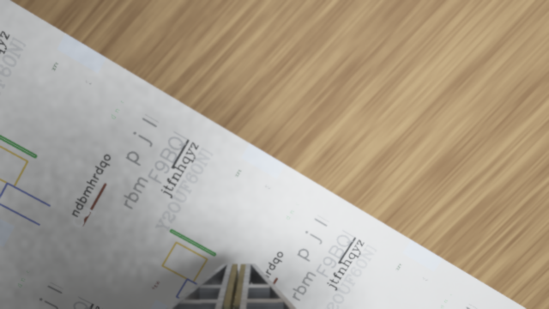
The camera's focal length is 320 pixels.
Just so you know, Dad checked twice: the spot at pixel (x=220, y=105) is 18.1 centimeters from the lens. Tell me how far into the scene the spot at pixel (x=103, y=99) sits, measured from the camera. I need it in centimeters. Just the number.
17.7
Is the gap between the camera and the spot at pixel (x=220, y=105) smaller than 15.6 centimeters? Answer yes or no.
no
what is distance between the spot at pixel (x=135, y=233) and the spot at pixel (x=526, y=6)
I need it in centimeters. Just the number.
26.3
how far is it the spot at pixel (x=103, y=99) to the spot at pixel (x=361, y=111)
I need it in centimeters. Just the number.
14.7
